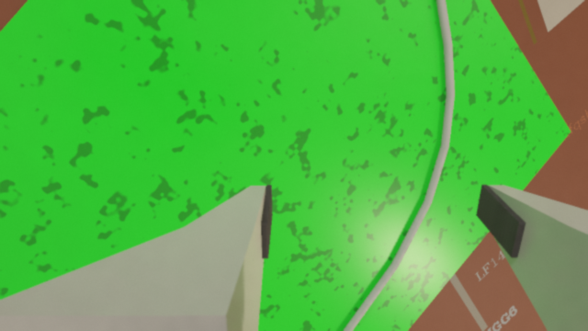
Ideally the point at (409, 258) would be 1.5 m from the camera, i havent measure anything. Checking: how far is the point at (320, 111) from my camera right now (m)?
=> 0.202 m.
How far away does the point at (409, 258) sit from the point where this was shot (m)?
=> 0.248 m.
